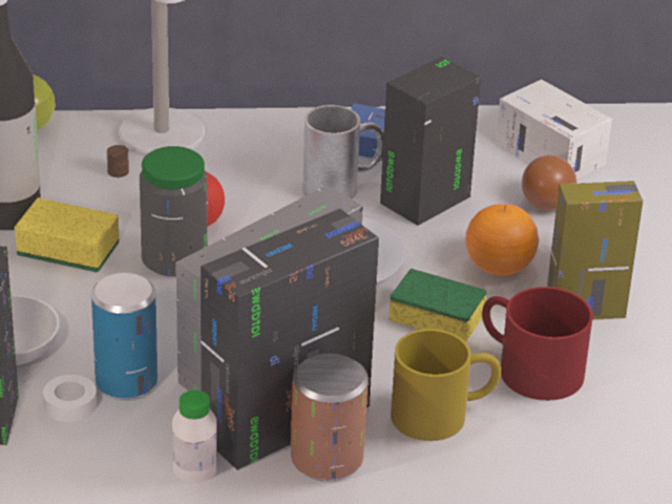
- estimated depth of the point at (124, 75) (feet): 9.4
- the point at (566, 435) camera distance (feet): 6.8
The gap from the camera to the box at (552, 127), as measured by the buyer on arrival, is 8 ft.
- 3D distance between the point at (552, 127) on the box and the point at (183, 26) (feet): 2.1
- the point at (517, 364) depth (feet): 6.9
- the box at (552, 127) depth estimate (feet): 8
